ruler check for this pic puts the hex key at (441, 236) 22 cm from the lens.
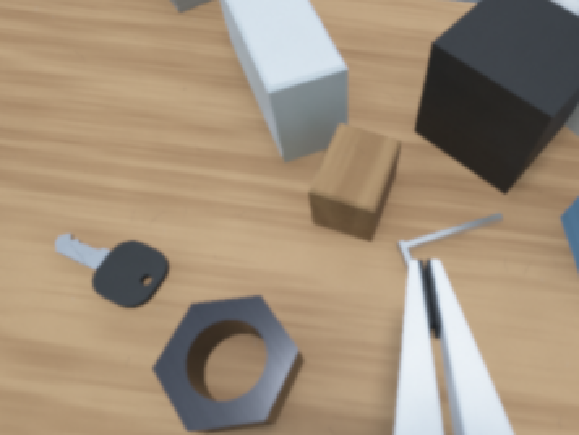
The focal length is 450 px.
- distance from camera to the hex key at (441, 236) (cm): 22
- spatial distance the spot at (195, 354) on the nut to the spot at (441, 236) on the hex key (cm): 12.8
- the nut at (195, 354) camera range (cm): 19.7
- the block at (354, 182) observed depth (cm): 20.5
